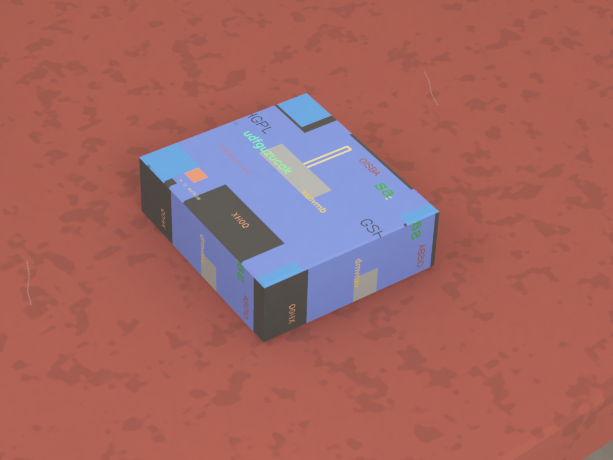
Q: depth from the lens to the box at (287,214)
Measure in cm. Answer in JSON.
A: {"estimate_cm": 61.9}
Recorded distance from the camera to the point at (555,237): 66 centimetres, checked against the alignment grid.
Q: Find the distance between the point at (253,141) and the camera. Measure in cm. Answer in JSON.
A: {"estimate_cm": 65.5}
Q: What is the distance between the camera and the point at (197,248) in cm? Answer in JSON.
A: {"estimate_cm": 63.2}
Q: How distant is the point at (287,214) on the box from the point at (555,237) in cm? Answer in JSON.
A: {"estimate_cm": 10.8}
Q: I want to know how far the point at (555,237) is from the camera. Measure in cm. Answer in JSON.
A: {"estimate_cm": 66}
